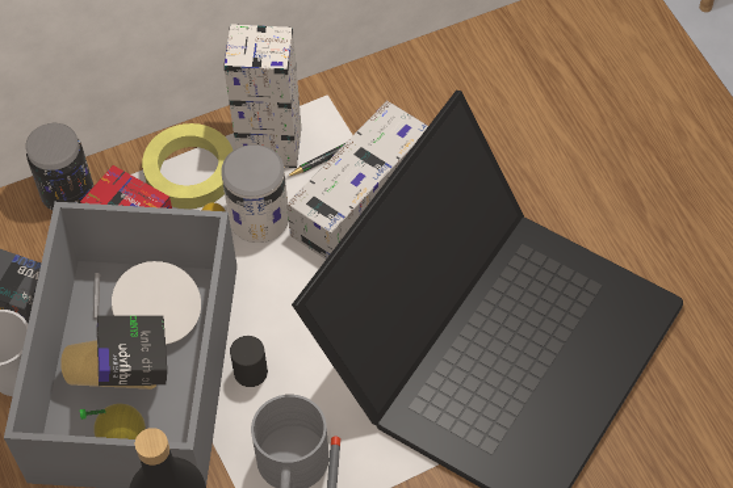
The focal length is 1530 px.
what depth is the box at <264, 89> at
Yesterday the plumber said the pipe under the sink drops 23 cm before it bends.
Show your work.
Real size ≈ 8.1 cm
Edge pixels: (229, 98), (297, 92)
Size in the image = √((297 − 229)² + (98 − 92)²) = 68 px
Distance from the camera = focal length × real size / size in the image = 1530 × 8.1 / 68 = 182.2 cm
